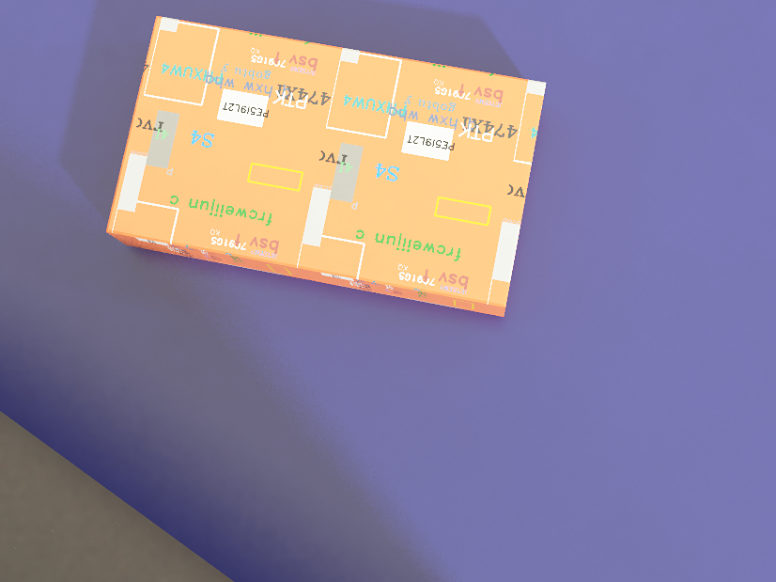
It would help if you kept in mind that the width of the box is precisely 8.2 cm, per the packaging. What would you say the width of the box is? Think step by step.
Physical size = 8.2 cm, as given
So the width is 8.2 cm.
